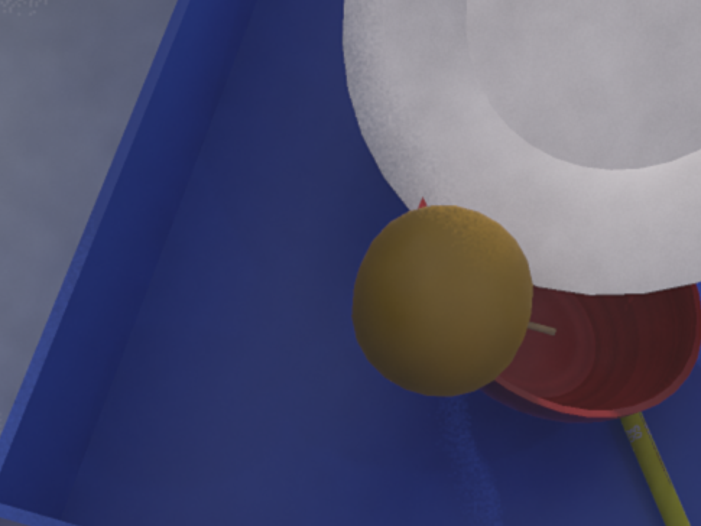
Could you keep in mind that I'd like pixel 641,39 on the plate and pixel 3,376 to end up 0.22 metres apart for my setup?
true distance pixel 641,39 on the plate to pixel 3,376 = 0.294 metres
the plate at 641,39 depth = 0.66 metres
